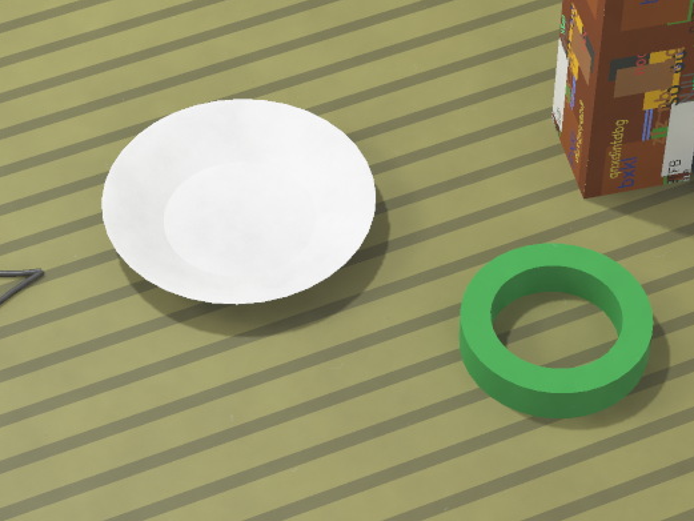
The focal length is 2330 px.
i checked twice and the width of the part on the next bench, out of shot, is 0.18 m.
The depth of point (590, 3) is 1.33 m.
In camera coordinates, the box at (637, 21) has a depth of 1.32 m.
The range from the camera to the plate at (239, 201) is 1.43 m.
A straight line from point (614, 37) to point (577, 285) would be 0.15 m long.
